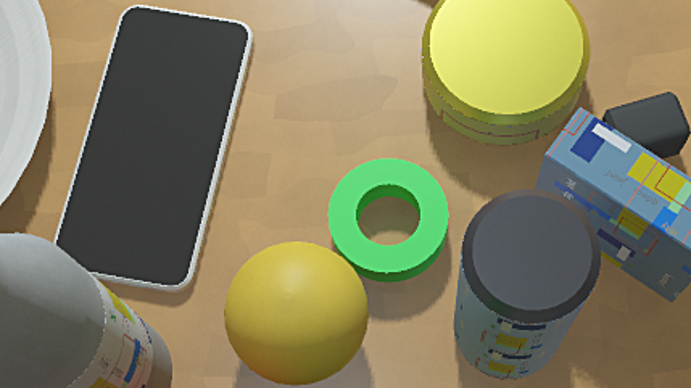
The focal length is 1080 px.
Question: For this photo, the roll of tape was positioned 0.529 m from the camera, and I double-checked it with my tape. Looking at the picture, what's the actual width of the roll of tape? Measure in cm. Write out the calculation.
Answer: Distance = 52.9 cm (as stated)
Opposite edges: (329, 219), (446, 219)
Apparent size = 446 - 329 = 117 px
Actual size = distance × apparent size / focal length = 52.9 × 117 / 1080 = 5.7 cm
